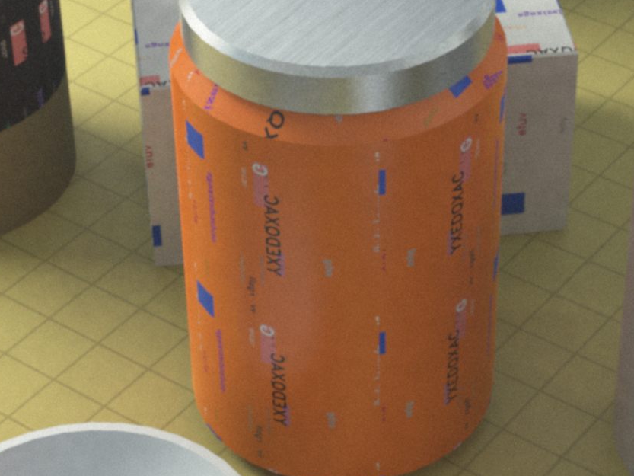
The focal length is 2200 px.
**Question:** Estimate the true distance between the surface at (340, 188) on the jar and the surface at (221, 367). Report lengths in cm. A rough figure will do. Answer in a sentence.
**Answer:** It comes to 8 centimeters.

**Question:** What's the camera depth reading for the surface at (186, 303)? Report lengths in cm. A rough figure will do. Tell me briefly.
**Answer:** Depth: 69 centimeters.

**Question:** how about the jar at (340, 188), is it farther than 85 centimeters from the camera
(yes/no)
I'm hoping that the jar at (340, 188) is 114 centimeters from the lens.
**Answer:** No

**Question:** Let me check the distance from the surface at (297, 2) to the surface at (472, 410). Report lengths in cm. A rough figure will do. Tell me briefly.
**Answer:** Approximately 14 centimeters.

